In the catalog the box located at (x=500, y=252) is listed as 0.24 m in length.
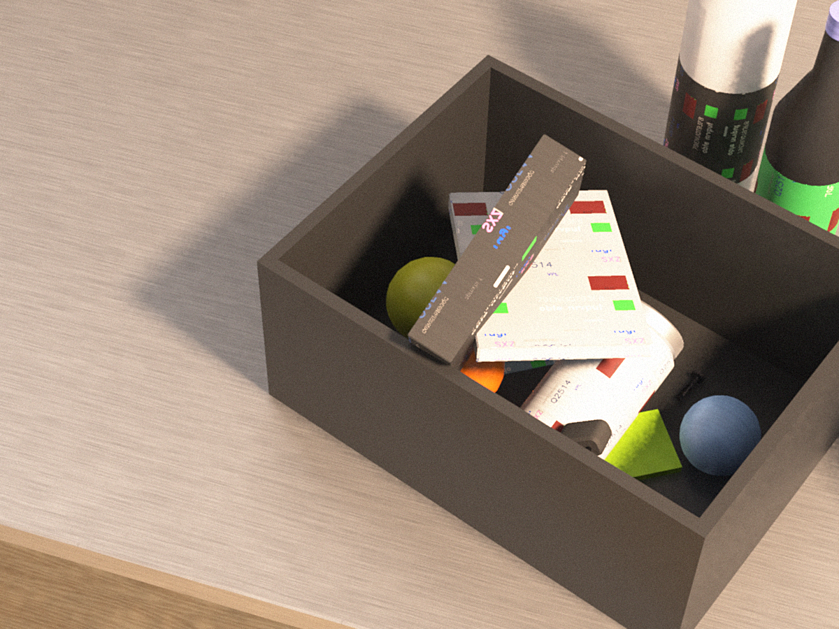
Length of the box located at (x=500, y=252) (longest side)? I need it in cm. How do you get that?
Actual span = 24.0 cm (from the question)
So the length is 24.0 cm.
